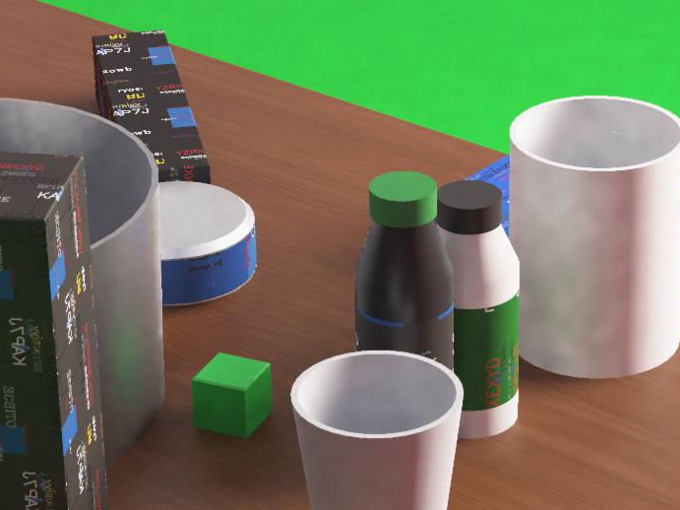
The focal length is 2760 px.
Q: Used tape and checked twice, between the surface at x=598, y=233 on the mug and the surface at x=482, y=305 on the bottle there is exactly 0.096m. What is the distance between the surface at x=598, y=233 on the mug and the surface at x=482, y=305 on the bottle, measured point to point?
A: 0.096m.
